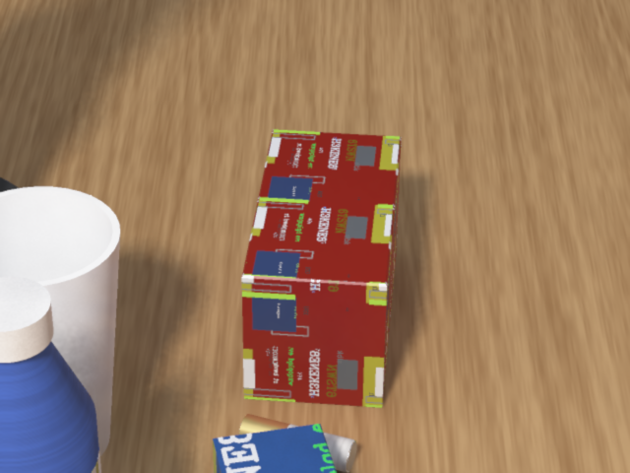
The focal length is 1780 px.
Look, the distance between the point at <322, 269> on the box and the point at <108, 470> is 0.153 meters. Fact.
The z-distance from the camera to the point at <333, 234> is 0.959 meters.
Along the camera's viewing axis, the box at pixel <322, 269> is 0.932 meters out.
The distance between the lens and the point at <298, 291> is 0.929 meters.
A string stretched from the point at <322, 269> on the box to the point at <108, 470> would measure 0.153 meters.
